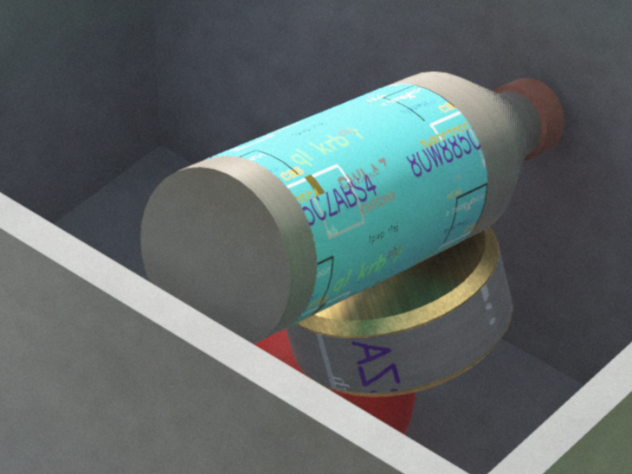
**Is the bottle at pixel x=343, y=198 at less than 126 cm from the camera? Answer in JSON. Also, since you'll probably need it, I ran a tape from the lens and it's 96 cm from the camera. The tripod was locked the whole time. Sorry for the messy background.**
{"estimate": true}

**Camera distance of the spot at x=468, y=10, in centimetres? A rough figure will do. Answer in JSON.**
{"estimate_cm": 111}

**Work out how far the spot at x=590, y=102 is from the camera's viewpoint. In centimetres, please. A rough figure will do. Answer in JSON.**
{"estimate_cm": 110}

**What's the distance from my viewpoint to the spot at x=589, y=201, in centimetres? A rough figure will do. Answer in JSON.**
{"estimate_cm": 113}

